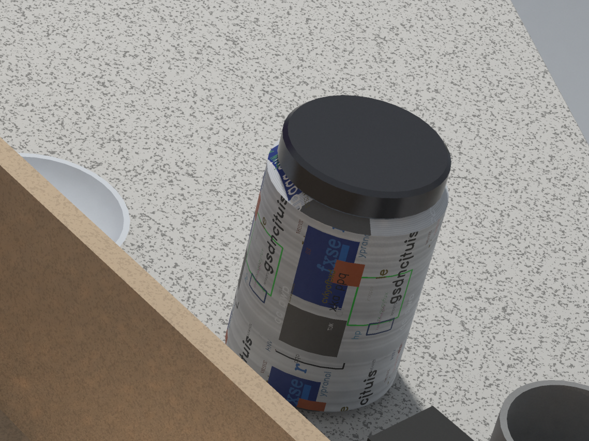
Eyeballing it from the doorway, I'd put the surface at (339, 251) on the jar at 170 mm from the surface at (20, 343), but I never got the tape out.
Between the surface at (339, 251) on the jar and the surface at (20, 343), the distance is 142 mm.
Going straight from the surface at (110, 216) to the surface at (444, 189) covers 187 mm.
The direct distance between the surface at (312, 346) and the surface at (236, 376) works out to 153 mm.
